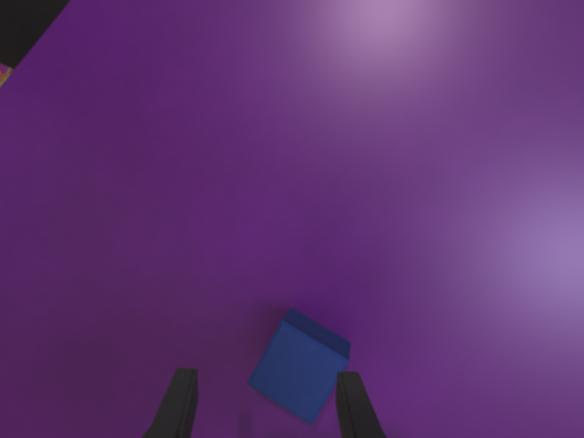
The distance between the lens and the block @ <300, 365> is 18 cm.
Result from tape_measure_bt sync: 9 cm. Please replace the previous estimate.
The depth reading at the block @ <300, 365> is 9 cm.
